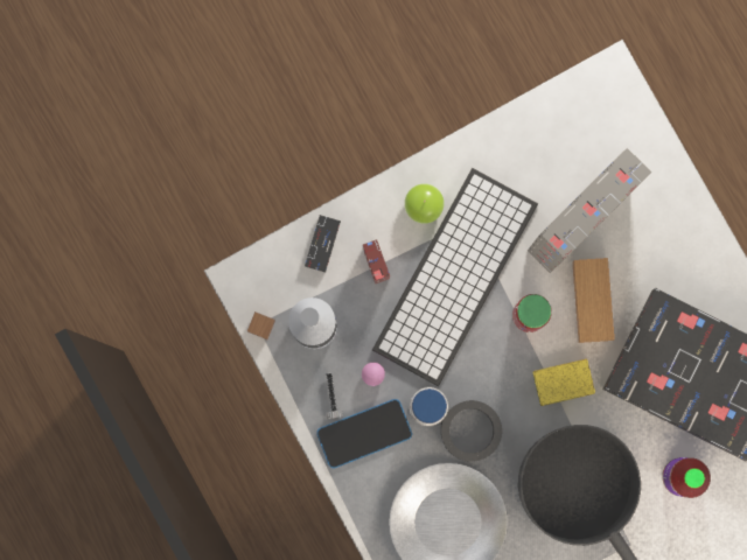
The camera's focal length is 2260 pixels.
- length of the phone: 15 centimeters
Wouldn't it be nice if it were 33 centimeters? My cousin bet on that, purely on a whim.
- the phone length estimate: 15 centimeters
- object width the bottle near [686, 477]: 7 centimeters
